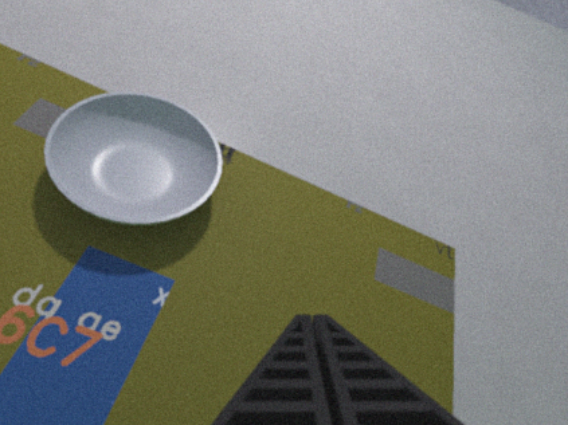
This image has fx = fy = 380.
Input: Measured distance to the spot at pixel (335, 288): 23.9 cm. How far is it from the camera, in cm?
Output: 23.9 cm, as you mentioned.
